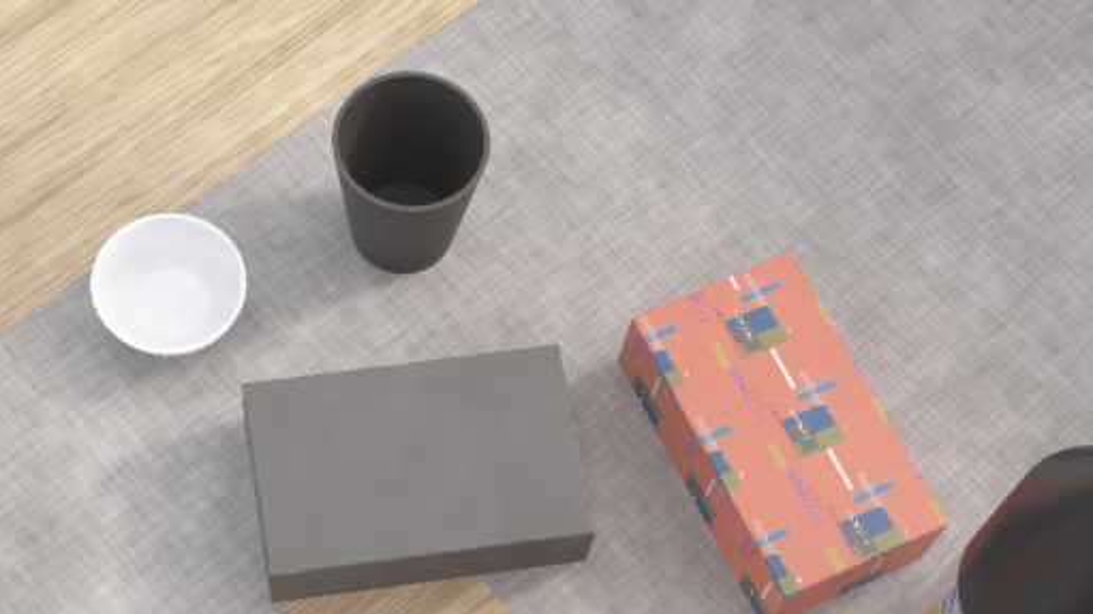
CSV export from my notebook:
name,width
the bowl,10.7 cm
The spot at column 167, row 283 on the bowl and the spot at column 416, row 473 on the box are 24.7 cm apart.
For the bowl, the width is 10.7 cm.
